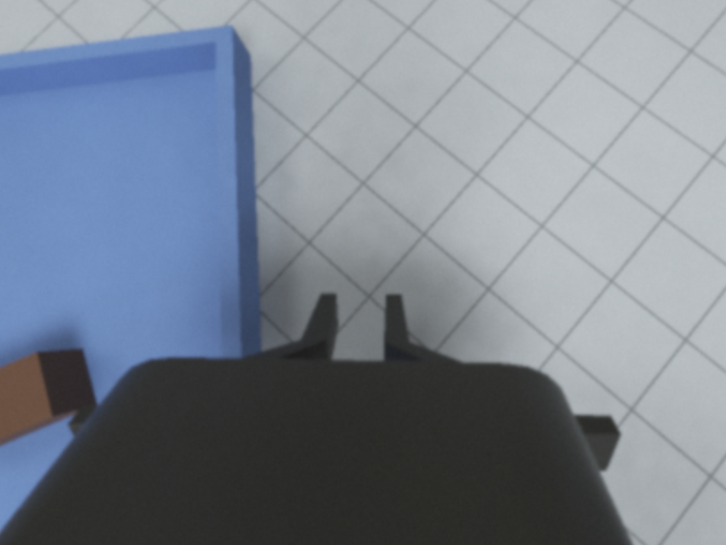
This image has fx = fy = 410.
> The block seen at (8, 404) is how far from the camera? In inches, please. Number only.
6.3
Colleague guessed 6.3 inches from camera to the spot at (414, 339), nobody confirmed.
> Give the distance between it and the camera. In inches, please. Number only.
6.6
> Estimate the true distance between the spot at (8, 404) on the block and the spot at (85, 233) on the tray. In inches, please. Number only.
2.7
